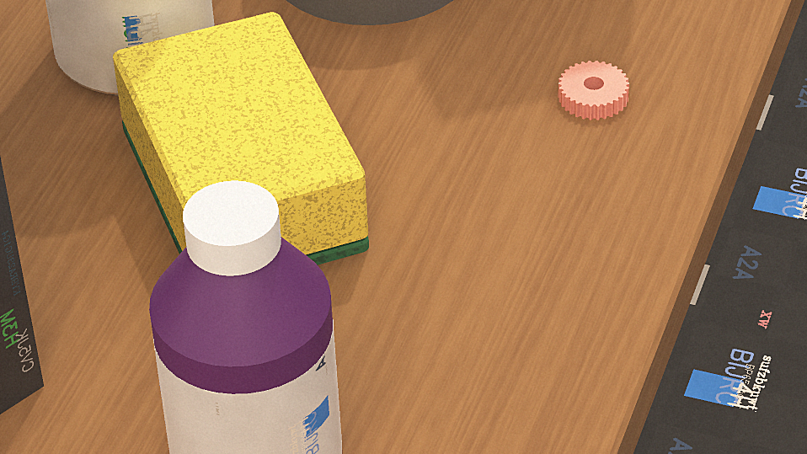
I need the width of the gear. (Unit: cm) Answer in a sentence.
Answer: It measures about 2.8 cm.
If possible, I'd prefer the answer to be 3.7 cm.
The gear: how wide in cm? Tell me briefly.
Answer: The gear: about 2.8 cm.
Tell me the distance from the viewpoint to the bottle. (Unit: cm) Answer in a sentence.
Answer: That's 82.9 cm.
